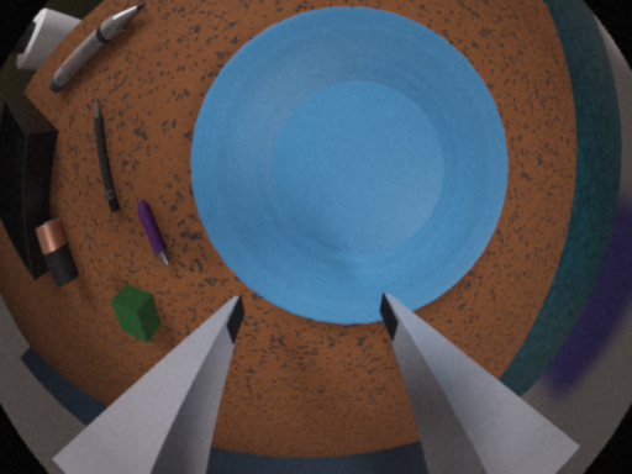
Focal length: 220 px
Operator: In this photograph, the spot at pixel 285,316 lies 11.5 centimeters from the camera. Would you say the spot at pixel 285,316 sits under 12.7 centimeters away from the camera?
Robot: yes
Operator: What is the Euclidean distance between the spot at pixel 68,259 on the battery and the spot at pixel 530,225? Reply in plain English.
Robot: 33.2 centimeters
